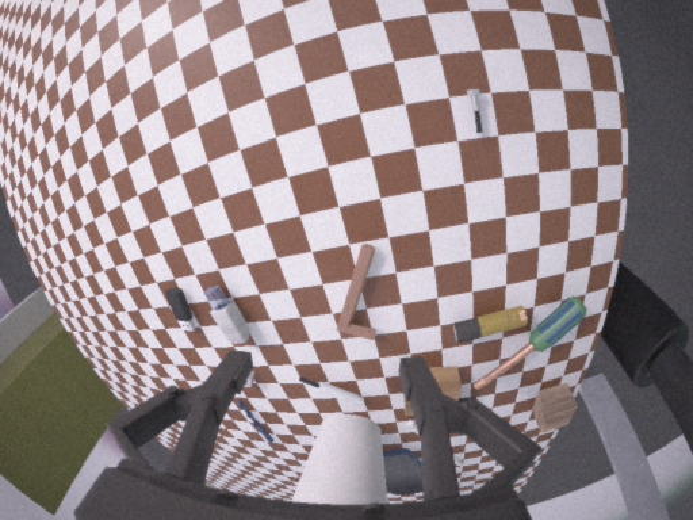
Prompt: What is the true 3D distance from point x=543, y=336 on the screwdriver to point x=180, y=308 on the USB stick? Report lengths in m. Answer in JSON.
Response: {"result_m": 0.27}

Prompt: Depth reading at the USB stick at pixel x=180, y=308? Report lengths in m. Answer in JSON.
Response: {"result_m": 0.203}

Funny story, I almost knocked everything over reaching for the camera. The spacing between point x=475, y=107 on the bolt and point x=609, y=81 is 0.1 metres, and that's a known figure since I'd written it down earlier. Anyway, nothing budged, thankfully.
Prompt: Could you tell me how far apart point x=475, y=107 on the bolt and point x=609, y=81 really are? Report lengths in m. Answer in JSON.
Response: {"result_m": 0.1}

